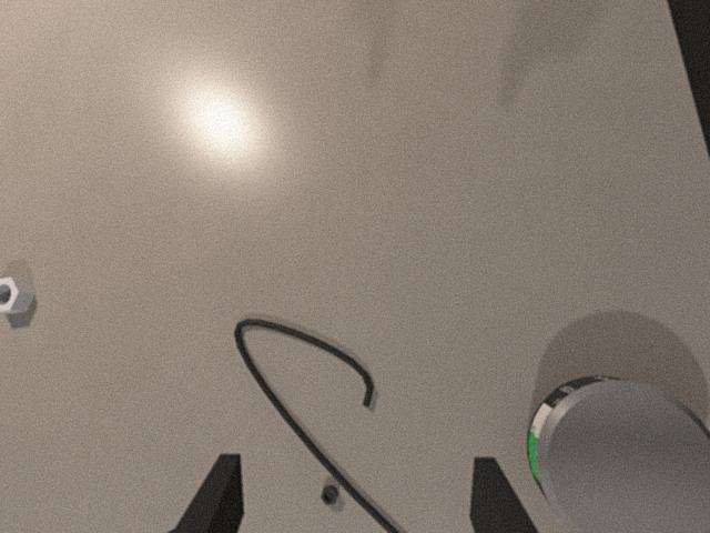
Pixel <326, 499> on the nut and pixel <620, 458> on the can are 166 millimetres apart.
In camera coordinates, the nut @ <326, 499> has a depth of 260 millimetres.
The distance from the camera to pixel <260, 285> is 295 millimetres.
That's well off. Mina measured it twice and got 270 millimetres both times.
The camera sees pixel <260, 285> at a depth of 270 millimetres.
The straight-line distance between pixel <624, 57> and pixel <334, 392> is 265 millimetres.
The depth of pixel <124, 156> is 307 millimetres.
